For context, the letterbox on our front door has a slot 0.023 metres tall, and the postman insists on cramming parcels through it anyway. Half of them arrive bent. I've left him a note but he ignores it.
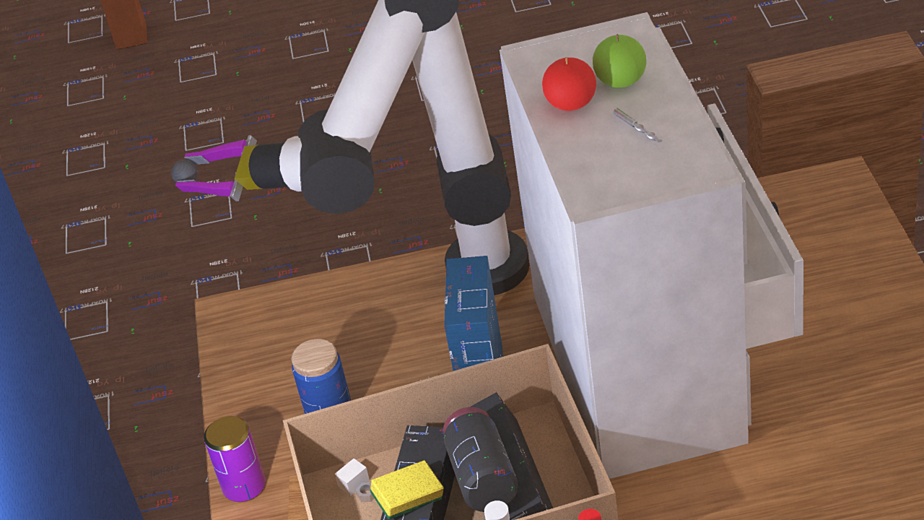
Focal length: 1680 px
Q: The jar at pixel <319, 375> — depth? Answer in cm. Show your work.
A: Actual size ≈ 7.1 cm
Edge pixels: (295, 380), (342, 367)
Size in pixels = √((342 - 295)² + (380 - 367)²) = 49 px
Distance = focal length × actual size / size in pixels = 1680 × 7.1 / 49 = 243.4 cm
